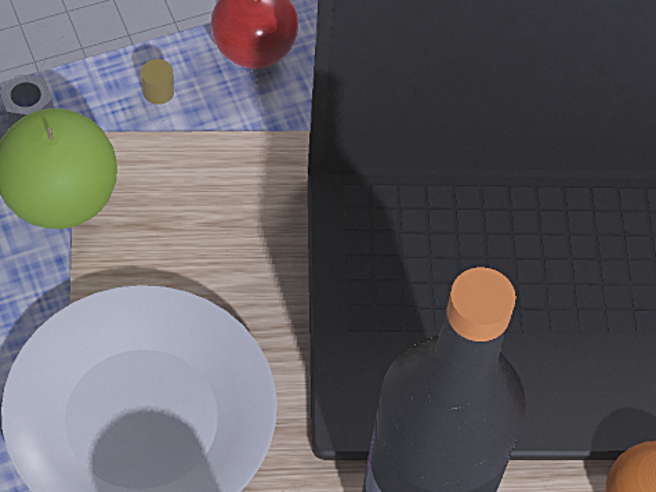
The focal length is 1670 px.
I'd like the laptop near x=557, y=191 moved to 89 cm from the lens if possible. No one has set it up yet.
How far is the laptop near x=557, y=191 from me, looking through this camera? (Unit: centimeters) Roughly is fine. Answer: 114
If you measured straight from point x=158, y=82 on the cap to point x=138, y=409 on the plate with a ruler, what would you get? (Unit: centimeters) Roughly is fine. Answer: 24
